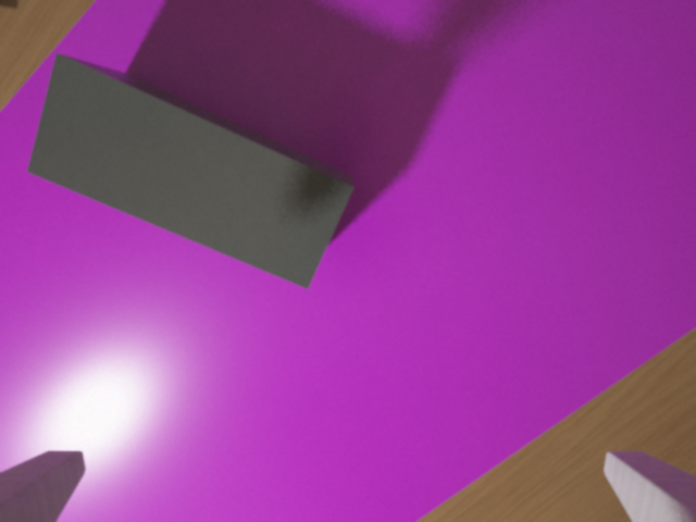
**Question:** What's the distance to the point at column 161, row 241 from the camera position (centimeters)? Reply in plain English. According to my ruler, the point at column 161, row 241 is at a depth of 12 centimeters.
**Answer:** In camera coordinates, the point at column 161, row 241 has a depth of 12 centimeters.

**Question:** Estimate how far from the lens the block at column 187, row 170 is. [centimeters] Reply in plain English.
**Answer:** Relative to the camera, the block at column 187, row 170 sits at a depth of 8.9 centimeters.

